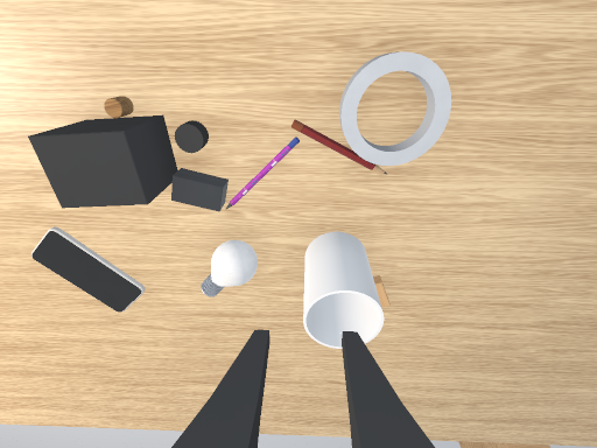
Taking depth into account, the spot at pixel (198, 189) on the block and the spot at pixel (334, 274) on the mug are 0.18 meters apart.
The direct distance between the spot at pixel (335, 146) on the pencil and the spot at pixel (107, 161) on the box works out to 0.22 meters.
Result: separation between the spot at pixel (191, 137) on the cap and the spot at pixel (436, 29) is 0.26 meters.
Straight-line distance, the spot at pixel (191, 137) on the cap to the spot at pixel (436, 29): 0.26 meters.
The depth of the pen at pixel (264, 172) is 0.35 meters.
